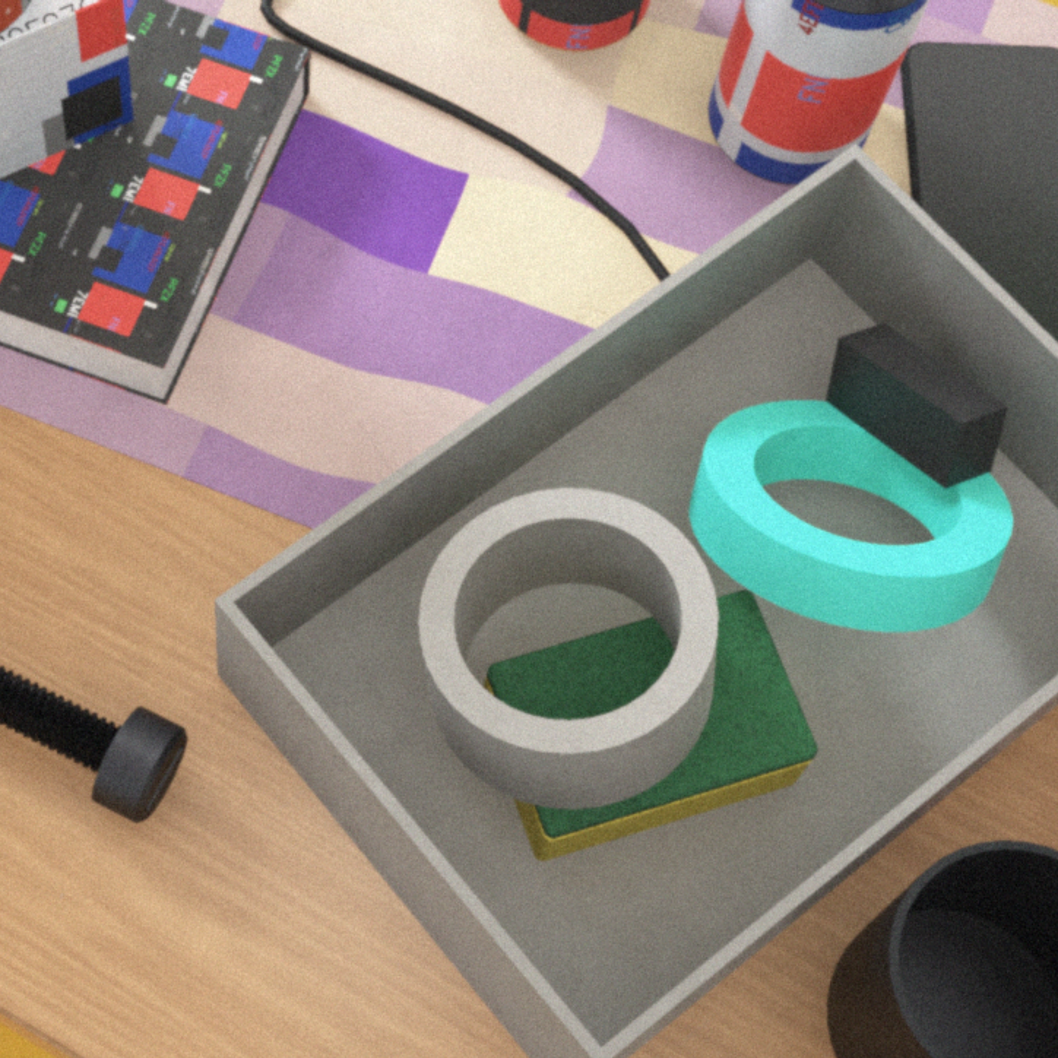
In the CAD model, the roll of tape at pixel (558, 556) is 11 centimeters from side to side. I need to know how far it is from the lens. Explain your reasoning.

Physical size = 11.0 cm, as given
Endpoints: (423, 648), (715, 648)
Size in pixels = 715 - 423 = 292 px
Focal length ~ 2250 px
Depth = focal length * physical size / size in pixels = 2250 * 11.0 / 292 = 84.8 cm
